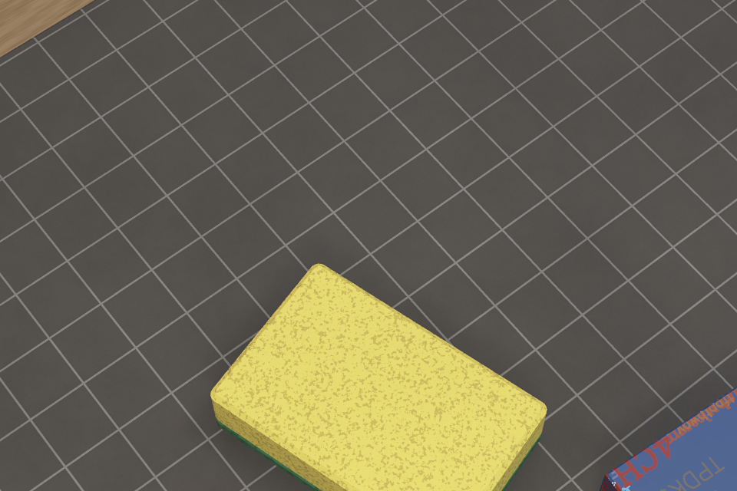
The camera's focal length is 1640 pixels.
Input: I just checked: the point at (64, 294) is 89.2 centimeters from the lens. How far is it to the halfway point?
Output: 44.6 centimeters
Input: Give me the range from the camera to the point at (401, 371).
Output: about 82.5 centimeters
